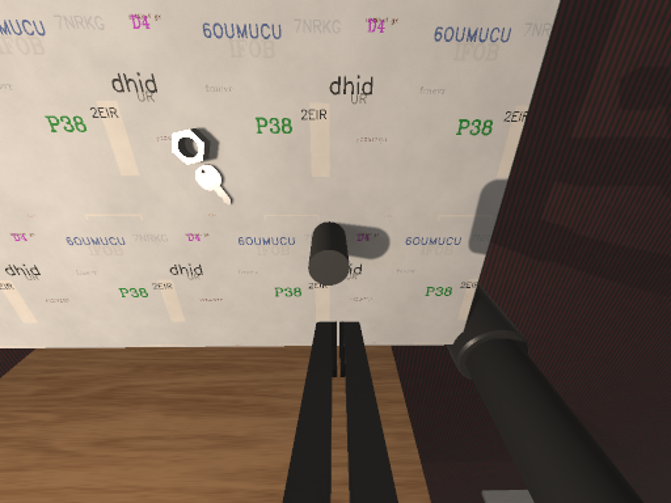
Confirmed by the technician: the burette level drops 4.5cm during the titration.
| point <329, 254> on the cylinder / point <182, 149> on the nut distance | 16cm. |
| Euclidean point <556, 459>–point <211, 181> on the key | 37cm. |
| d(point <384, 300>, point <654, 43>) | 129cm. |
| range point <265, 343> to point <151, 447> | 47cm. |
